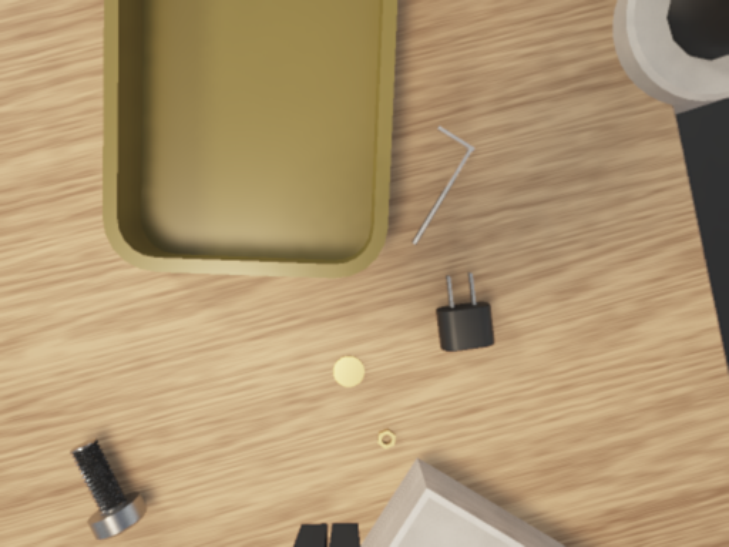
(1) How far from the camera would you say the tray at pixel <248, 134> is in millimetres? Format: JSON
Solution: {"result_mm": 352}
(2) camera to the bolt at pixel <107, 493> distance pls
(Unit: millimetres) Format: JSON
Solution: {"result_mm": 349}
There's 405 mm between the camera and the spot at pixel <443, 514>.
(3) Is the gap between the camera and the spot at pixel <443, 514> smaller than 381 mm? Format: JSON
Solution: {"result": false}
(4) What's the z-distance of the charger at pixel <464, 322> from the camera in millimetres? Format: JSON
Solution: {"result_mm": 375}
